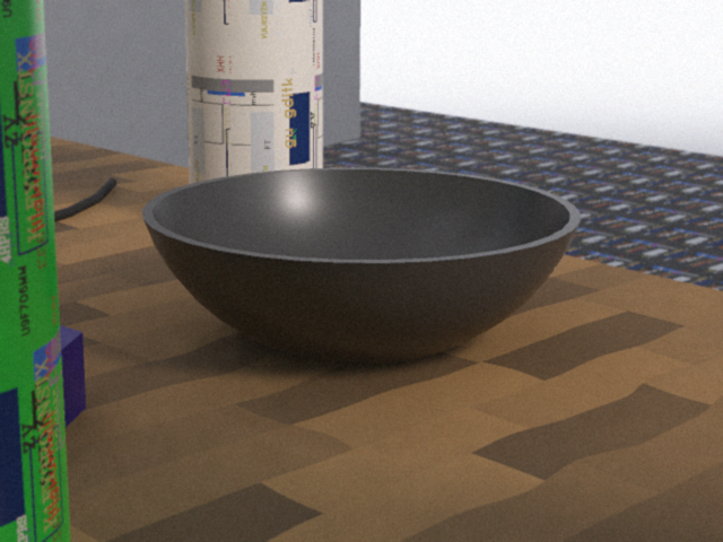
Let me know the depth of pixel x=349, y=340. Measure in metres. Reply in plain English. About 0.355 meters.
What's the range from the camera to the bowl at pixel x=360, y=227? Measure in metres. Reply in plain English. 0.449 meters from the camera.
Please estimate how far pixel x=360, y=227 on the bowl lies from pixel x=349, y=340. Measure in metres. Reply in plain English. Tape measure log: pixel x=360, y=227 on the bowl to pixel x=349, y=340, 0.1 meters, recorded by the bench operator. 0.1 meters, going by the figure you gave.
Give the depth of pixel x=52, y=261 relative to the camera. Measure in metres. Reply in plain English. The depth is 0.231 meters.
